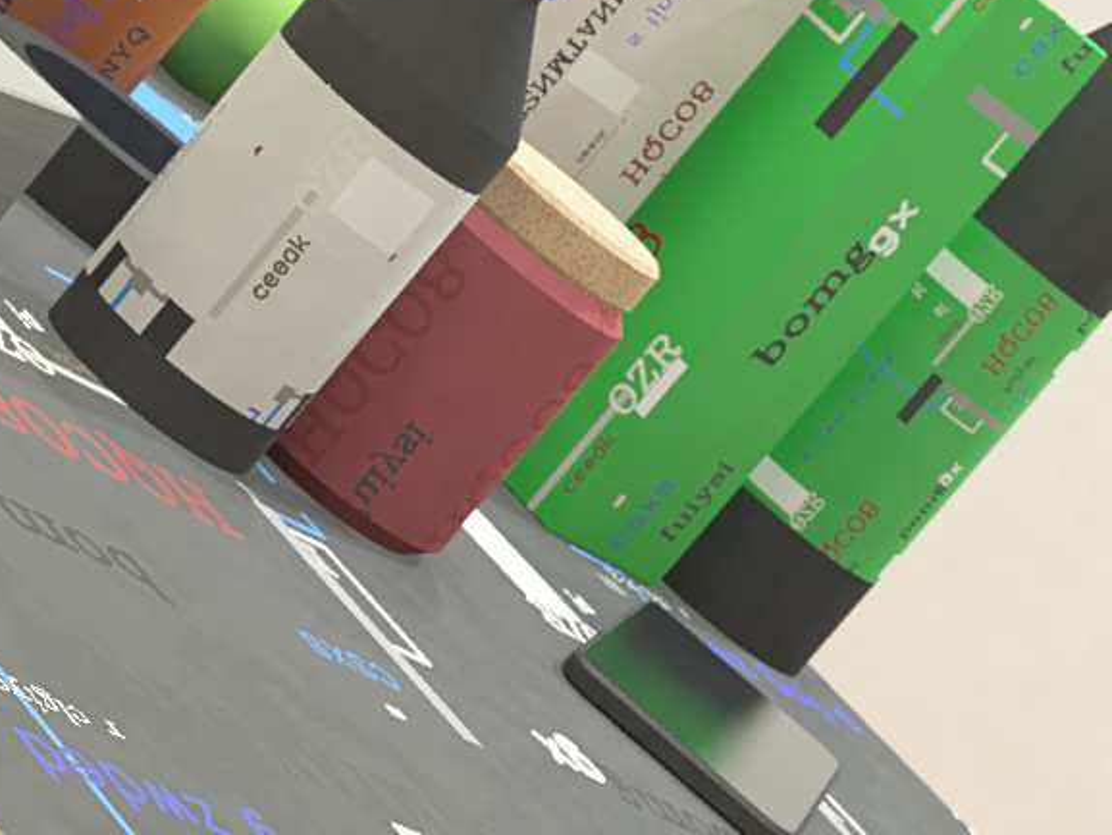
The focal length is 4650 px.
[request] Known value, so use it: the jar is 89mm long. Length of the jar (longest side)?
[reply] 89mm
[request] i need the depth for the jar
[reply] roughly 976mm
